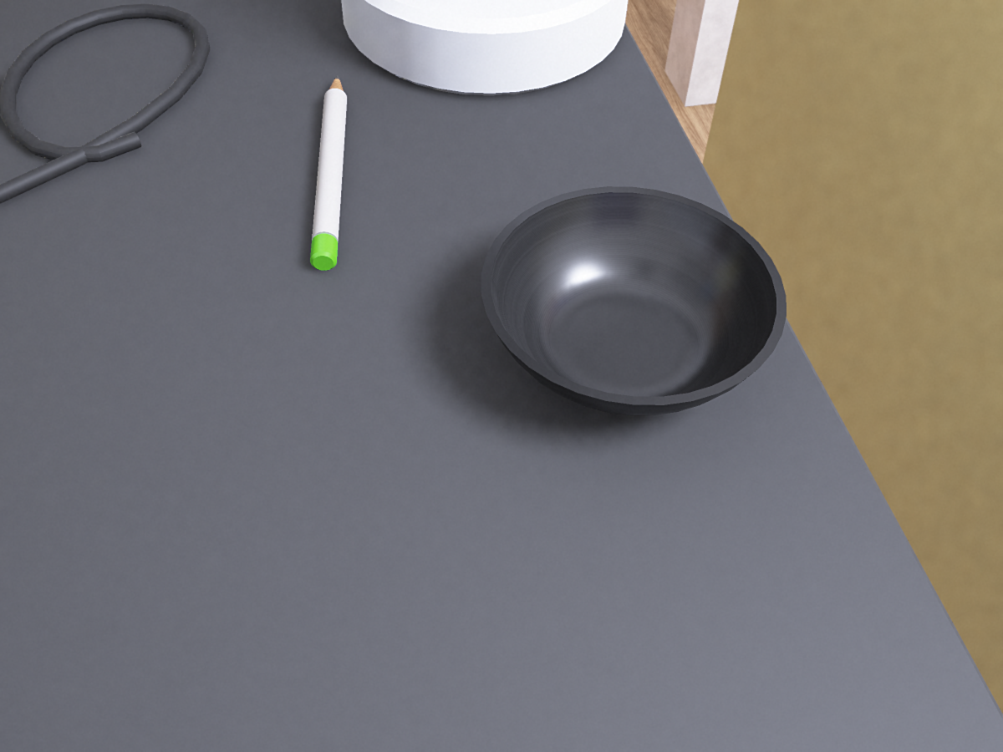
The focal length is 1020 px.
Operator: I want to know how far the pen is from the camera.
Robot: about 0.372m
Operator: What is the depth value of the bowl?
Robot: about 0.344m
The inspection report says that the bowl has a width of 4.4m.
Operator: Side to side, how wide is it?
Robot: About 0.092m, going by the photo. Is 4.4m a typo?
